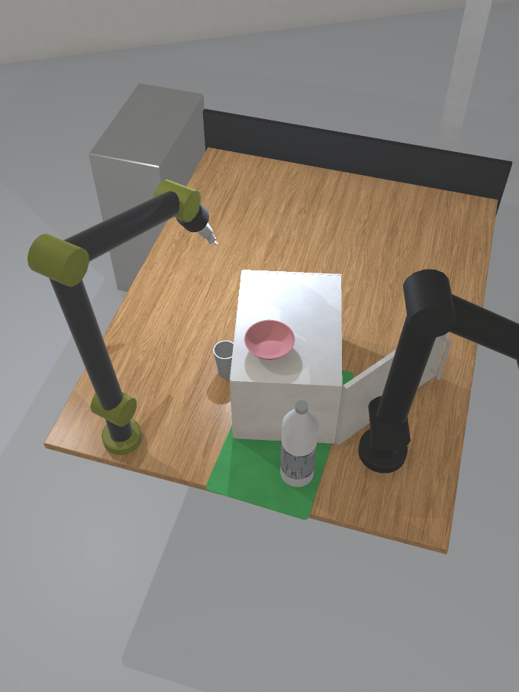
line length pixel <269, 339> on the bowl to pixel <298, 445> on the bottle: 0.29 m
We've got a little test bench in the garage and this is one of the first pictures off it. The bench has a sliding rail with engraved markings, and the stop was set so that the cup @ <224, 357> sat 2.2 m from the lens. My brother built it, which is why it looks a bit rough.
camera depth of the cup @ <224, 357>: 2.2 m
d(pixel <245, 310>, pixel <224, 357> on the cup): 0.24 m
